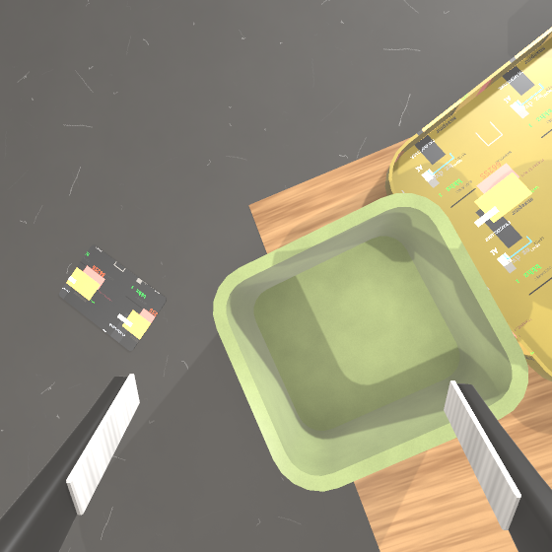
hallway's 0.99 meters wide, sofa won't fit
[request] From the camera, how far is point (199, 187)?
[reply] ~0.328 meters
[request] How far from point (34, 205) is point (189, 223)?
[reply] ~0.149 meters
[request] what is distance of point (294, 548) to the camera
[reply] ~0.288 meters
